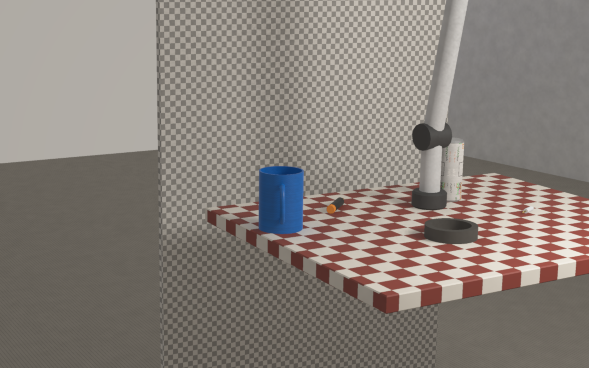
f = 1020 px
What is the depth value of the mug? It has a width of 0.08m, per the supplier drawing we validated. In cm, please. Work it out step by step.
Actual span = 8.0 cm (given)
Edge pixels: (258, 200), (303, 200)
Span in the image = 303 - 258 = 45 px
Depth = focal length * actual span / span in the image = 1020 * 8.0 / 45 = 181.3 cm
